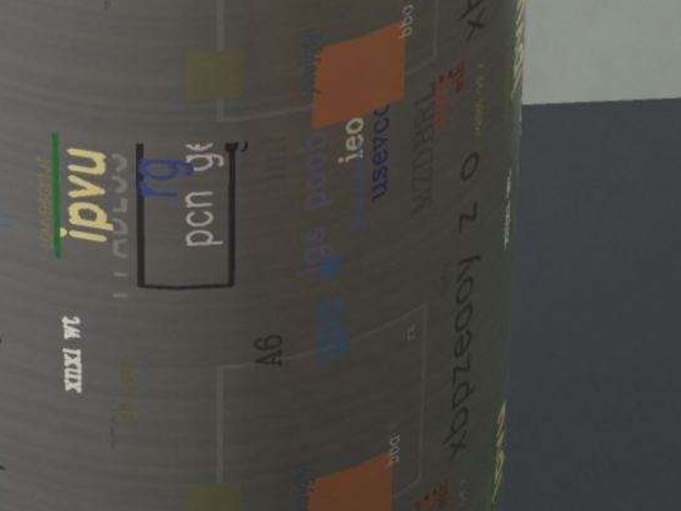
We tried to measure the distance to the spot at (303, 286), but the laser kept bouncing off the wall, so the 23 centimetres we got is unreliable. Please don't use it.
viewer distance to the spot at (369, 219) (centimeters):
46.3
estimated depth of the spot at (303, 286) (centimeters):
46.3
